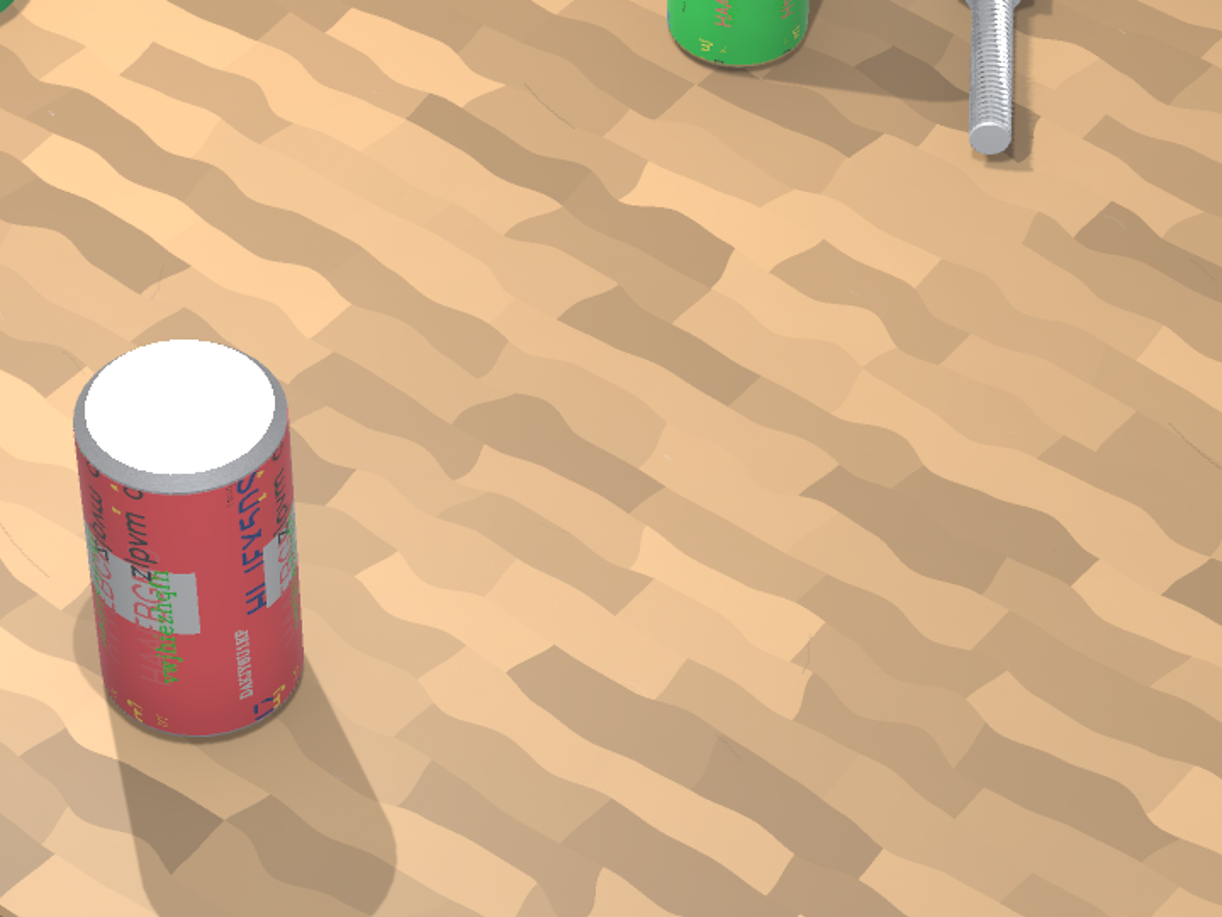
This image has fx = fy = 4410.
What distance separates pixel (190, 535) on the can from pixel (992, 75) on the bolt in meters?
about 0.42 meters

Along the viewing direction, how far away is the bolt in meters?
about 1.62 meters

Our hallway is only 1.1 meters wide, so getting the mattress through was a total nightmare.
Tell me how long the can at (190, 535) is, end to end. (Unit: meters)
about 0.13 meters

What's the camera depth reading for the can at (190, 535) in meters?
about 1.35 meters

